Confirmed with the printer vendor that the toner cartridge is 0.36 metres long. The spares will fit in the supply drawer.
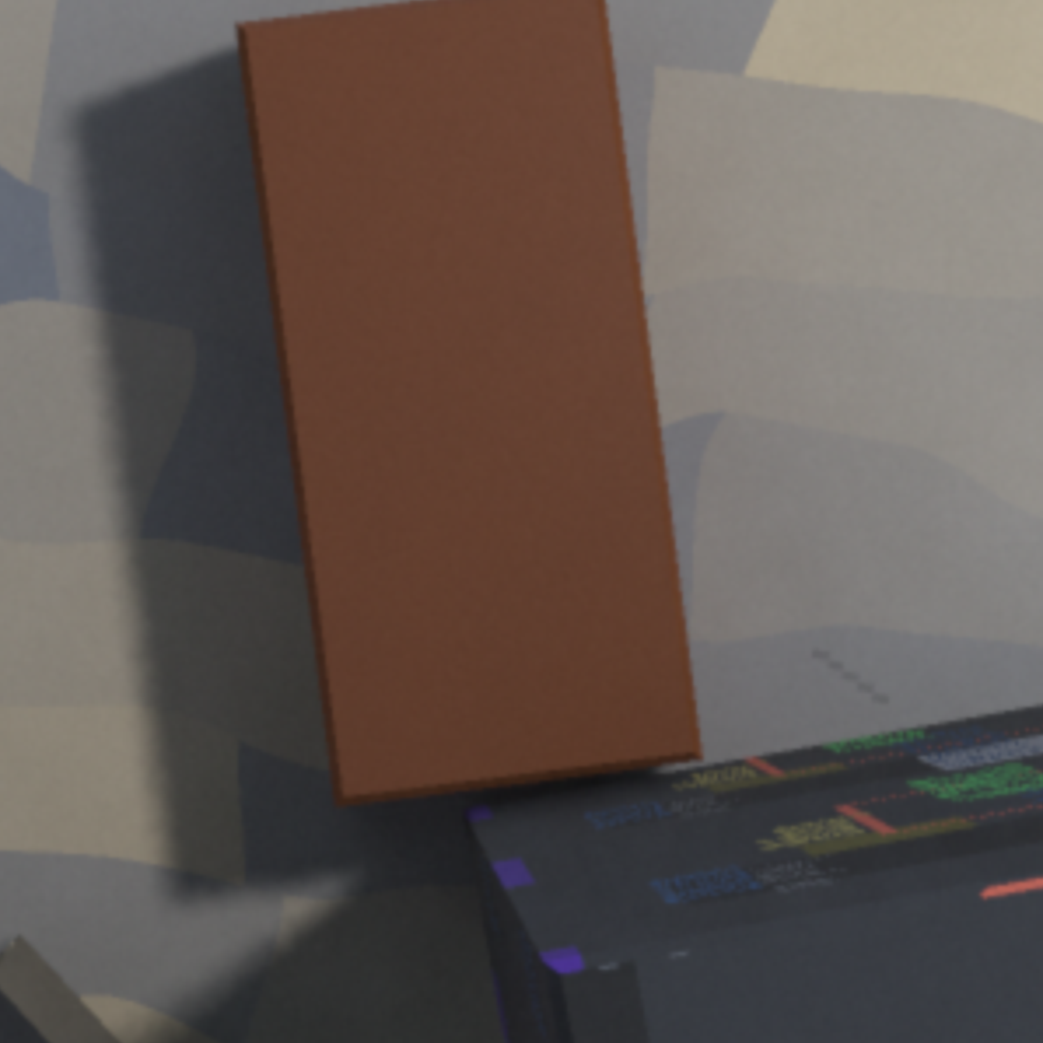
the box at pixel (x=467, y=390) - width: 0.031 metres
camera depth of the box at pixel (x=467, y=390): 0.558 metres
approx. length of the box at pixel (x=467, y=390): 0.065 metres
